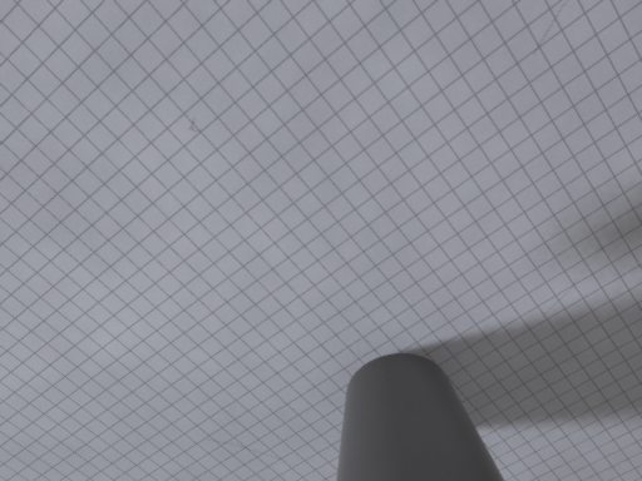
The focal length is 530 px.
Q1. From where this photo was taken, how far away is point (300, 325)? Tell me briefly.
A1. Approximately 8.5 in.

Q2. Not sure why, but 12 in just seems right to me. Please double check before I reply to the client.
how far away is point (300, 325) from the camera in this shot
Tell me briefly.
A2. I'd estimate 8.5 in.

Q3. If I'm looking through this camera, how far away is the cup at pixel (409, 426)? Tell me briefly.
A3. Its depth is about 7 in.

